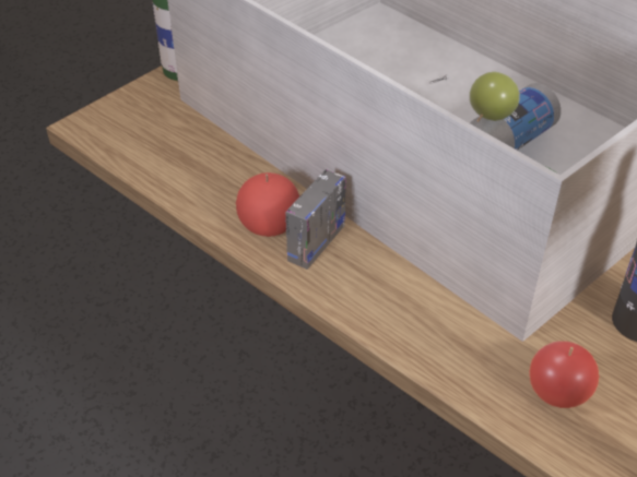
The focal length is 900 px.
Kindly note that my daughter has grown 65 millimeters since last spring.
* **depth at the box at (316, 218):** 989 millimeters.
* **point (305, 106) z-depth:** 1037 millimeters.
